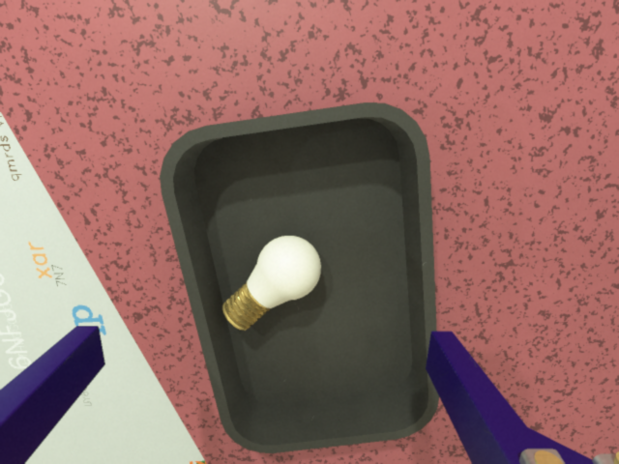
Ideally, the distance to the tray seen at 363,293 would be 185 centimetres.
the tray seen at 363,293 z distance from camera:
18 centimetres
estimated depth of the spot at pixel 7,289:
18 centimetres
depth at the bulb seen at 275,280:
15 centimetres
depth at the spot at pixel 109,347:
20 centimetres
